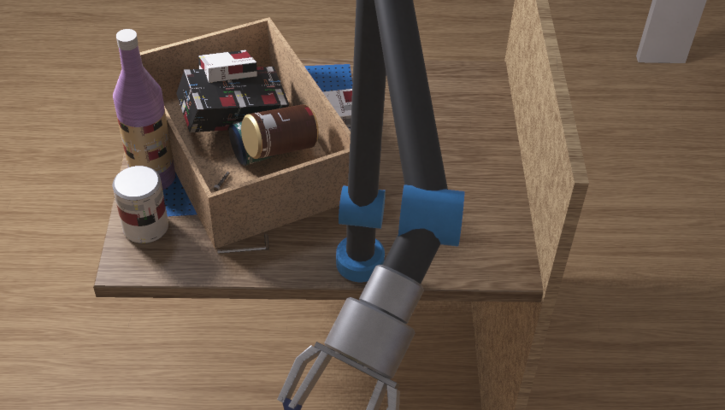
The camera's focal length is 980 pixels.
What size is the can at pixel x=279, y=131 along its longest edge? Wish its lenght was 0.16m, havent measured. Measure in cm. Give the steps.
Distance from the camera ≈ 160.6 cm
Opposite edges: (242, 138), (318, 124)
Span in the image = √((318 - 242)² + (138 - 124)²) = 77 px
Real span = distance from the camera × span in the image / focal length = 160.6 × 77 / 980 = 12.6 cm
